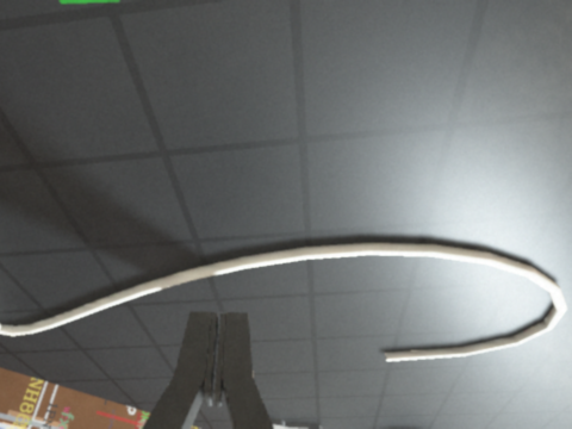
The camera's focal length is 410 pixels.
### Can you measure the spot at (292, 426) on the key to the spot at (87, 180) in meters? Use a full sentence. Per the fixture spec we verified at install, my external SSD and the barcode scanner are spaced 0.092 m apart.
A string stretched from the spot at (292, 426) on the key to the spot at (87, 180) would measure 0.203 m.

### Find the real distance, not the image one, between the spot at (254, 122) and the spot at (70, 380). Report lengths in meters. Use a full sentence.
As the crow flies, the spot at (254, 122) to the spot at (70, 380) is 0.176 m.

